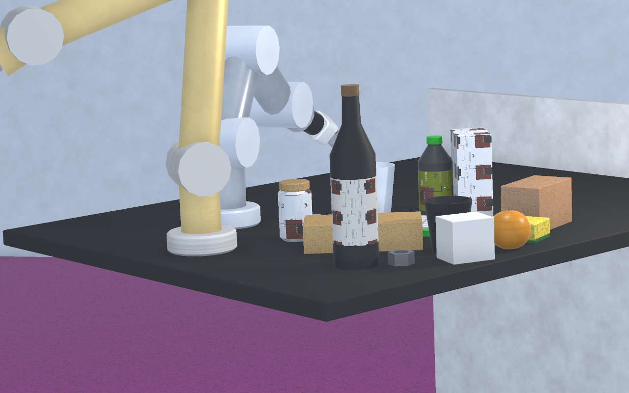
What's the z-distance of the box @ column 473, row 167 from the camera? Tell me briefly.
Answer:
3.19 m, roughly.
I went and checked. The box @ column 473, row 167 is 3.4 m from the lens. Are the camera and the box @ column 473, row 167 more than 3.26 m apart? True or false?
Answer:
True
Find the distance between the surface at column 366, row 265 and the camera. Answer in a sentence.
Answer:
That's 3.02 m.
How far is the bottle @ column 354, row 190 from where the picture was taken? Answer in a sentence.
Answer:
The camera is 2.99 m from the bottle @ column 354, row 190.
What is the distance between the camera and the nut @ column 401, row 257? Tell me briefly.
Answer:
3.03 m from the camera.
